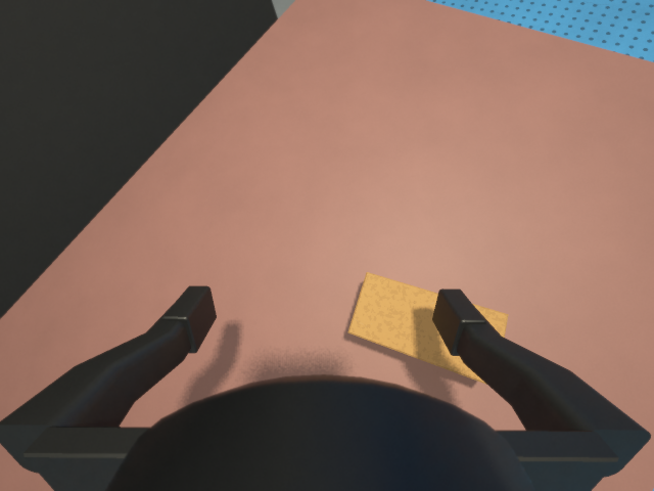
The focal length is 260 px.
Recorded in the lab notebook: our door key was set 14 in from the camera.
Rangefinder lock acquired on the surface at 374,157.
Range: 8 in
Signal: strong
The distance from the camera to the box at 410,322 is 6 in.
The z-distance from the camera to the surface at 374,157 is 8 in.
